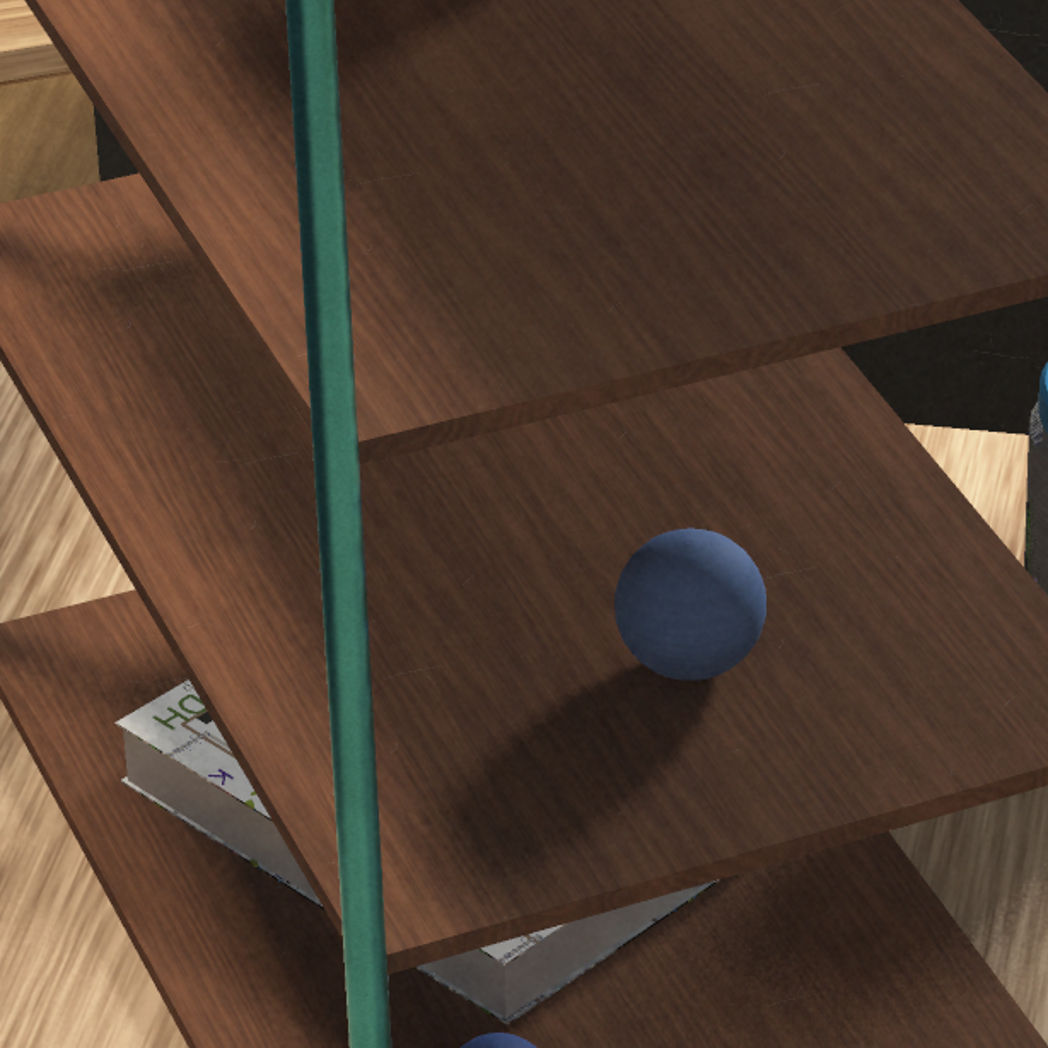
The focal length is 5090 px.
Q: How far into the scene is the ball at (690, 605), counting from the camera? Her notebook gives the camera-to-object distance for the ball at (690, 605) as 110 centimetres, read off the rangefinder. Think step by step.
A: Depth = 110.0 cm (from the question)
No estimate is needed, so the answer is 110.0 cm.
